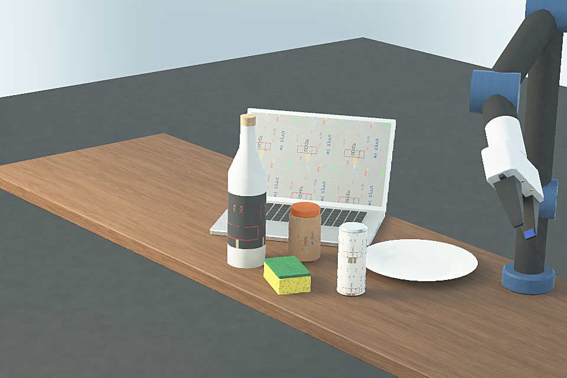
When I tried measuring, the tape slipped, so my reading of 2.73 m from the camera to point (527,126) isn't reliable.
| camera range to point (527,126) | 2.68 m |
